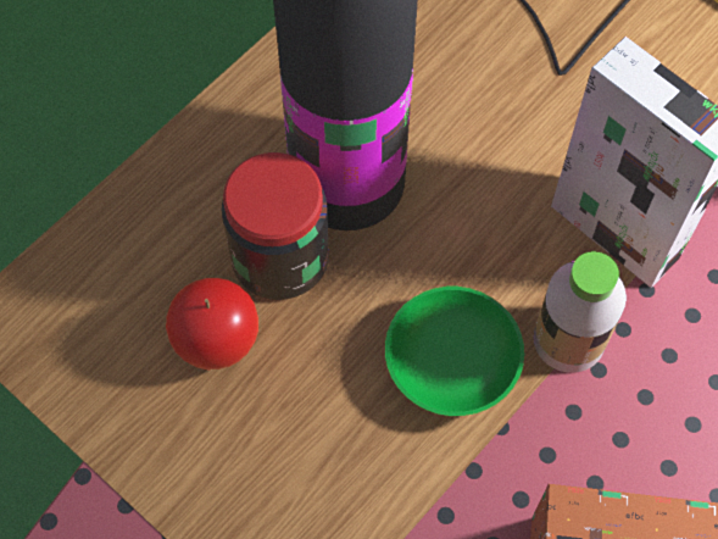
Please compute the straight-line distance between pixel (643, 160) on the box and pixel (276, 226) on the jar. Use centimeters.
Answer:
24.4cm
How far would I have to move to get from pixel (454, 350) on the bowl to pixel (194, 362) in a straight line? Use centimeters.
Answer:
18.5cm
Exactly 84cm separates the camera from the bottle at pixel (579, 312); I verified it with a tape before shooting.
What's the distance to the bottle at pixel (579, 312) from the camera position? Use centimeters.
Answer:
84cm
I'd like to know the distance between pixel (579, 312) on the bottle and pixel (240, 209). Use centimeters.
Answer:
23.5cm
